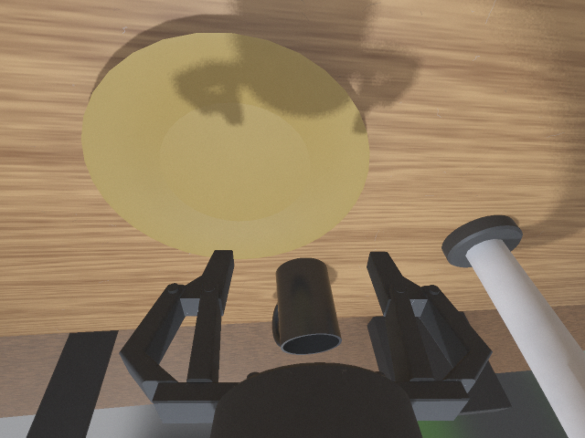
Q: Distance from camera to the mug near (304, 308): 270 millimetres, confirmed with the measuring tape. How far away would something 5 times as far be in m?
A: 1.35 meters
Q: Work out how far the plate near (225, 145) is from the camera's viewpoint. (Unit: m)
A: about 0.191 meters
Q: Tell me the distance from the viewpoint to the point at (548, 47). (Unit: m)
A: about 0.167 meters
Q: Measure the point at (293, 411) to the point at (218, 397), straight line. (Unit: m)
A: about 0.027 meters
